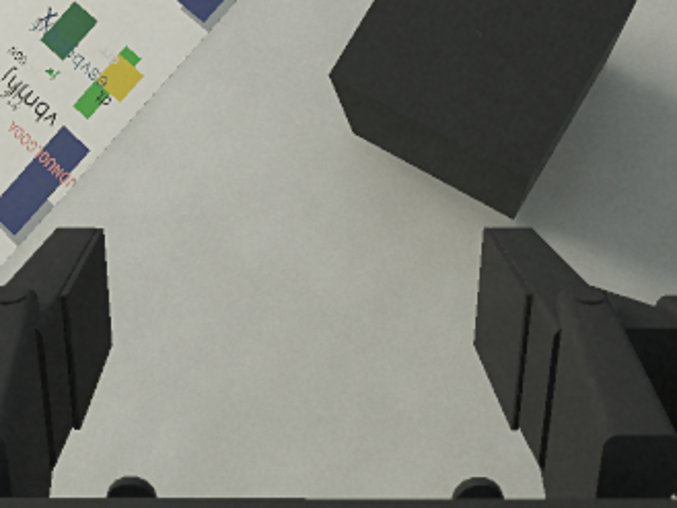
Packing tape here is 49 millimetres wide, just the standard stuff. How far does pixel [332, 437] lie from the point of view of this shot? 233 millimetres
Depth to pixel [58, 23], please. 260 millimetres
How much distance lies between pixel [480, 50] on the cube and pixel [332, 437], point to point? 109 millimetres
